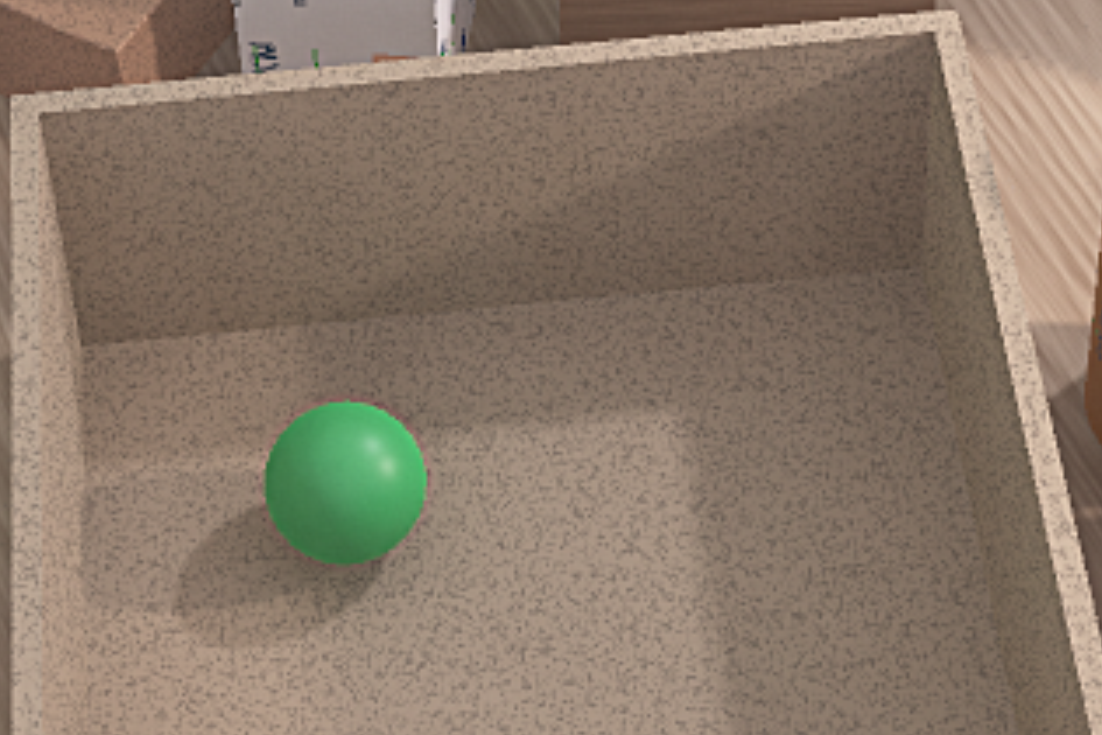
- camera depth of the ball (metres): 1.23
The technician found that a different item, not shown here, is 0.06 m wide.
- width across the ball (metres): 0.05
